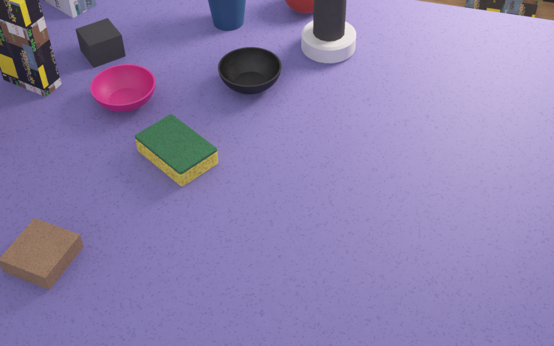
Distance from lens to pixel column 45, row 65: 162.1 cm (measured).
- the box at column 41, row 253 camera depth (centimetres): 132.8
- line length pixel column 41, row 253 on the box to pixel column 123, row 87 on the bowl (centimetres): 47
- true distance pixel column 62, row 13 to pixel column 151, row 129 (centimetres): 52
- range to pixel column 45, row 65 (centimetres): 162.1
